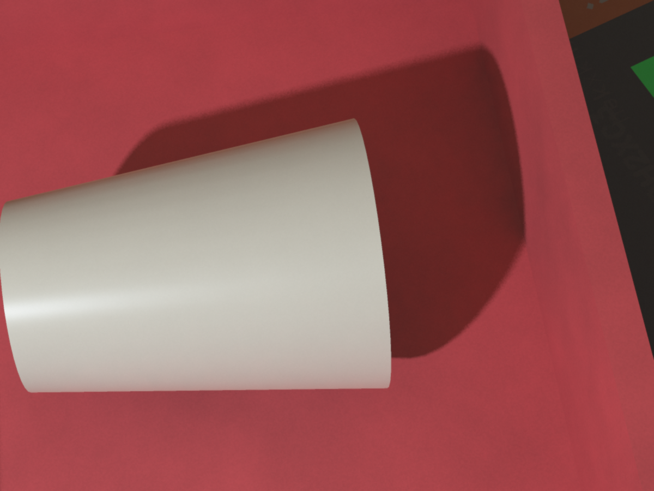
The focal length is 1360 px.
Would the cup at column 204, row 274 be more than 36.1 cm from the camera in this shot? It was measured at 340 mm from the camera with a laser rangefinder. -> nope
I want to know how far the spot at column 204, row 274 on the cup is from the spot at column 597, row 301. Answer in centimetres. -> about 9.8 cm
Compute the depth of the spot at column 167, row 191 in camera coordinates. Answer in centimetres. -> about 35 cm
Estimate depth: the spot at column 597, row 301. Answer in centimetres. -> about 33.9 cm
